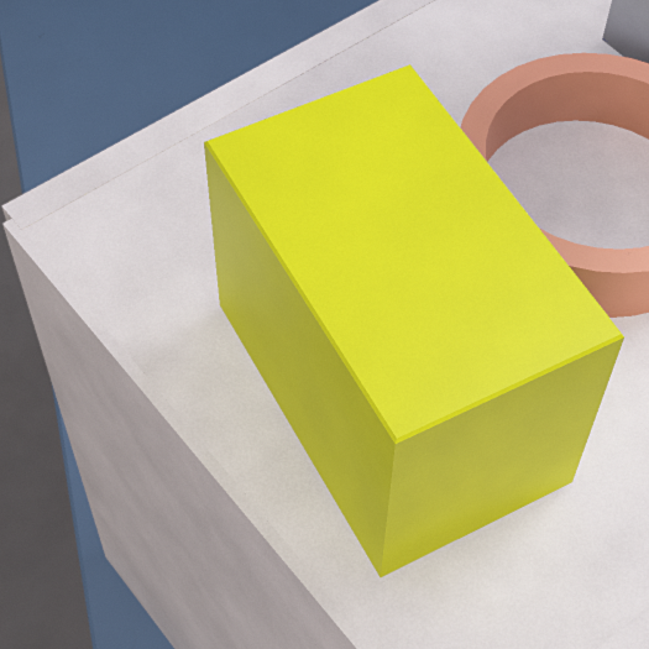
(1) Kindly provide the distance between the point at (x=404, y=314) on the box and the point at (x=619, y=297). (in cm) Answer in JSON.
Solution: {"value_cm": 11.2}
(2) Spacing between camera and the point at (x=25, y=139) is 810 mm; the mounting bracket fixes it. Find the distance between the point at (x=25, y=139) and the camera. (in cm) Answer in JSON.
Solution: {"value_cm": 81}
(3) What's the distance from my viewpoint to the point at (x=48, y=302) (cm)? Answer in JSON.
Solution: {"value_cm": 44}
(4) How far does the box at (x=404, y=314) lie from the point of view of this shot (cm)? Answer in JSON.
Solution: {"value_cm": 32}
